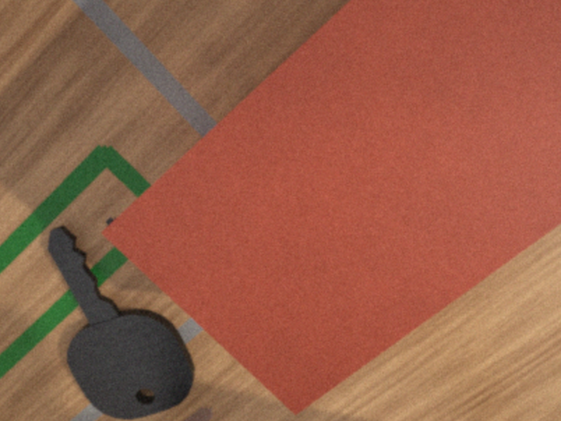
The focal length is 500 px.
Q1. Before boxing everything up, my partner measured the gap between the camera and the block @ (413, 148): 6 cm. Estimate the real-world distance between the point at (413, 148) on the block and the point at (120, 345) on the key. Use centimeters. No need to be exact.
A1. I get 8 cm.

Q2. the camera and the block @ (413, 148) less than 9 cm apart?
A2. Yes.

